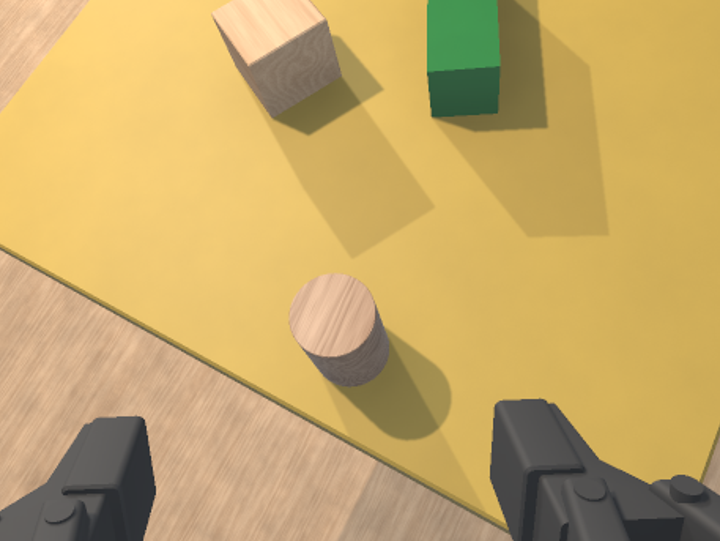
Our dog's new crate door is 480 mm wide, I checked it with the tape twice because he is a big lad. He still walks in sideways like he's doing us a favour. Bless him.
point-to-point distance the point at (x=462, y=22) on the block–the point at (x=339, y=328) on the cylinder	210 mm
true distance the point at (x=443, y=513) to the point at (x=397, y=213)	820 mm
